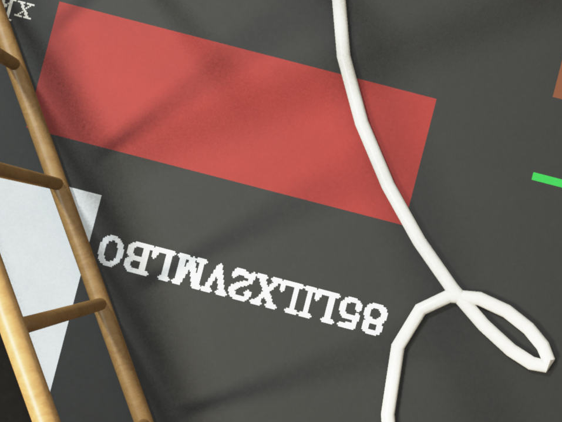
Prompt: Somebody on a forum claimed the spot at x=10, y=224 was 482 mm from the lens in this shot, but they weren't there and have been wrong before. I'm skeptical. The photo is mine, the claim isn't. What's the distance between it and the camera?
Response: Approximately 640 mm

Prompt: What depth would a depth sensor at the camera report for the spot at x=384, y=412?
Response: Approximately 631 mm

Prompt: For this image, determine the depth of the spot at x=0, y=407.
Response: Approximately 588 mm

